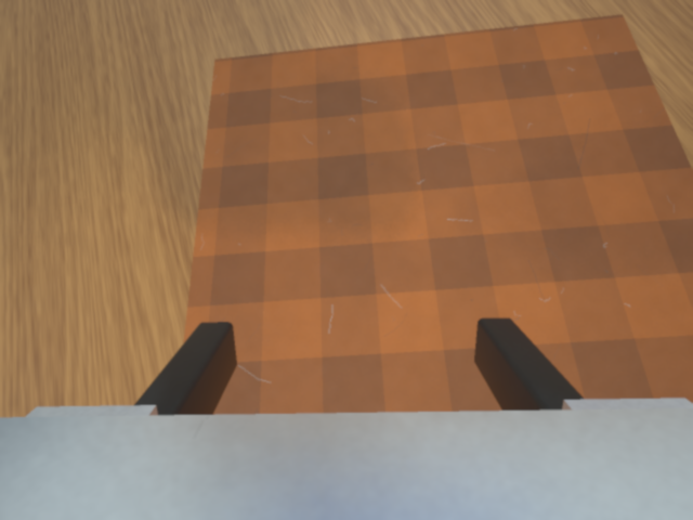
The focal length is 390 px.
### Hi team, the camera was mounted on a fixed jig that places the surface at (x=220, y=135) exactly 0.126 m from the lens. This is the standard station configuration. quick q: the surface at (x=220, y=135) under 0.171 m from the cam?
yes

